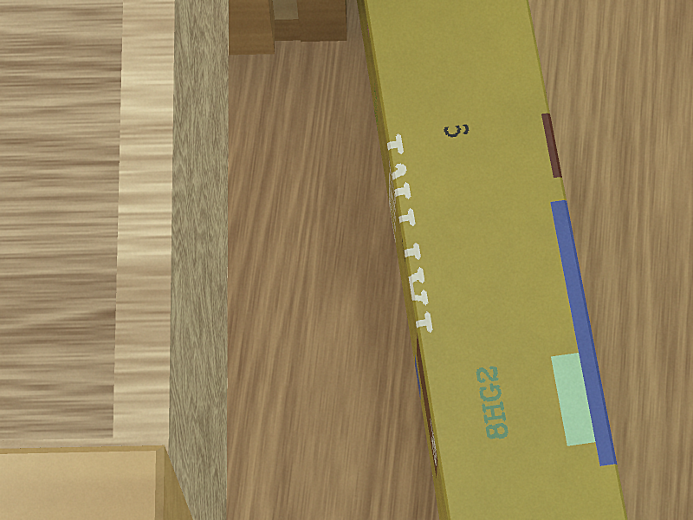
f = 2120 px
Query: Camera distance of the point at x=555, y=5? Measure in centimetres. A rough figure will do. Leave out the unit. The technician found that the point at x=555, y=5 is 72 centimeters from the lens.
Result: 72
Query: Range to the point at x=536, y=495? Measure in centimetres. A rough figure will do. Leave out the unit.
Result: 62
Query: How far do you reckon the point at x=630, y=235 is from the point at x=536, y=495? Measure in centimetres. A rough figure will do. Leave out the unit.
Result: 11
